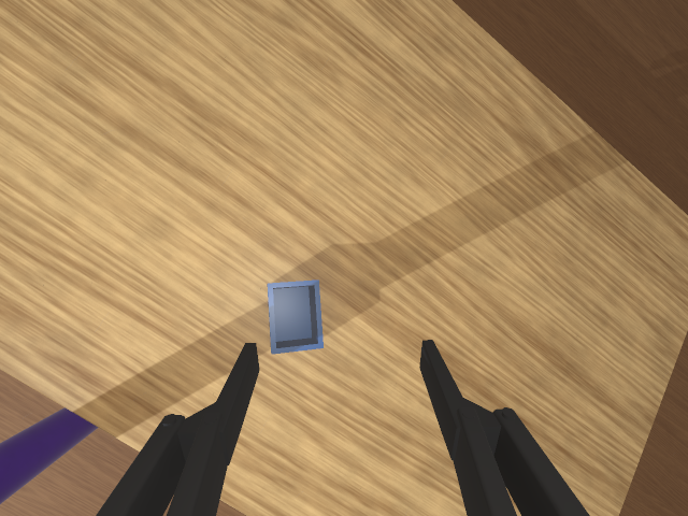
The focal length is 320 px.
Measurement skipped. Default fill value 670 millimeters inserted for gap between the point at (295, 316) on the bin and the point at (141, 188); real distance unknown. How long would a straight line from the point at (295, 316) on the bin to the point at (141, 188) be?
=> 292 millimeters
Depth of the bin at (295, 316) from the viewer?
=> 498 millimeters
